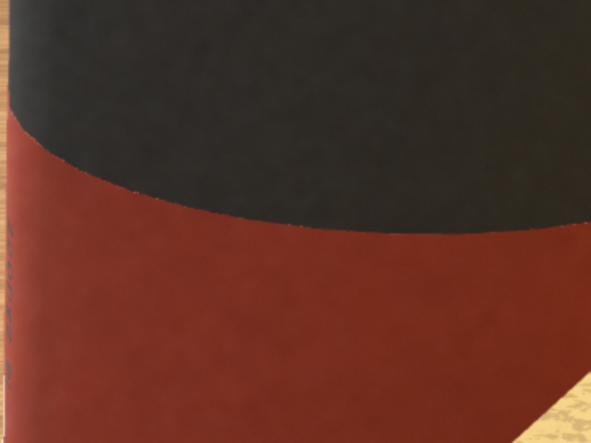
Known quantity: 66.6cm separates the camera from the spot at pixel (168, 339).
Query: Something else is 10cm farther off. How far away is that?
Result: 76.6cm
